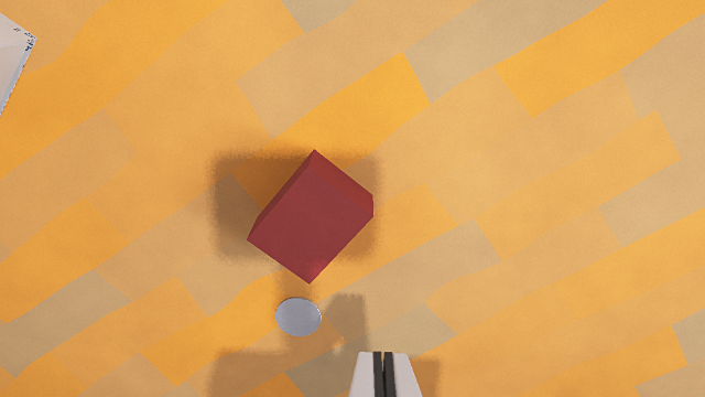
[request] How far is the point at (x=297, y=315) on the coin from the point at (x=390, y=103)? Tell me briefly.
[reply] Somewhere around 12.9 centimeters.
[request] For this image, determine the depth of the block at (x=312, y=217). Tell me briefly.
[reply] Depth: 23.1 centimeters.
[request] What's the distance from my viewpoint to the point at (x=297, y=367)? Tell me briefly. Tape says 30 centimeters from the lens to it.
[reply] That's given as 30 centimeters.
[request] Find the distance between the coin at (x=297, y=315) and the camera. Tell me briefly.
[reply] The depth is 28.3 centimeters.
